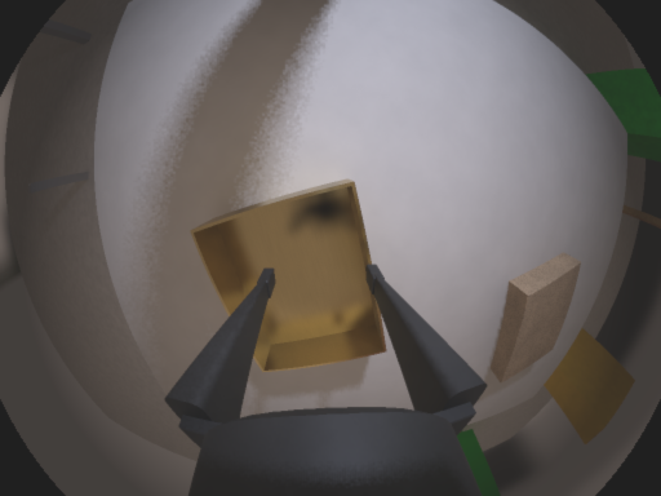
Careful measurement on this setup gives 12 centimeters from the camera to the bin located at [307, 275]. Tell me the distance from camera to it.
12 centimeters
